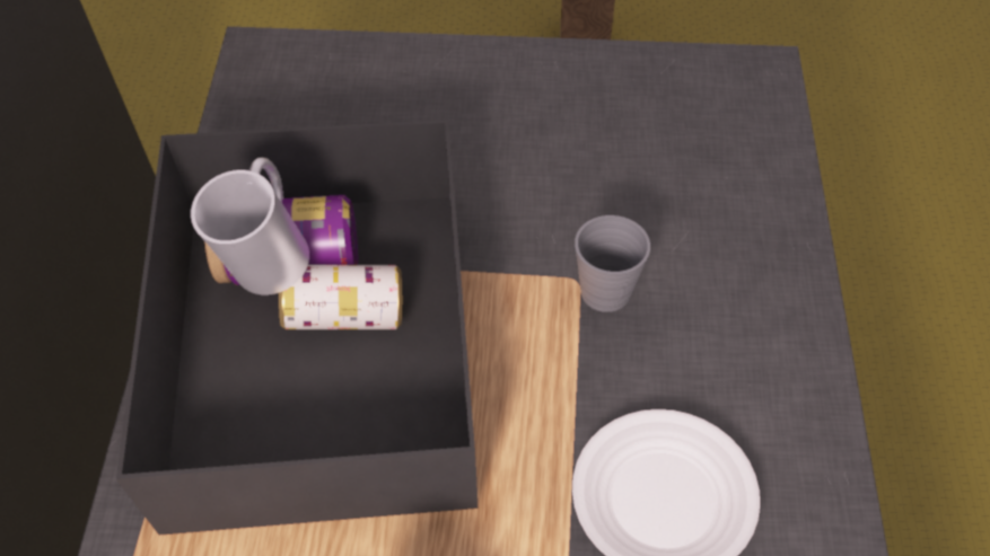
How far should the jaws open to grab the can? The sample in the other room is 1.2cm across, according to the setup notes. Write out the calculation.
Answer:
Depth ≈ 100.0 cm
Endpoints: (340, 265), (340, 328)
Size in the image = 328 - 265 = 63 px
Focal length ≈ 990 px
Actual size = depth × size in the image / focal length = 100.0 × 63 / 990 = 6.4 cm
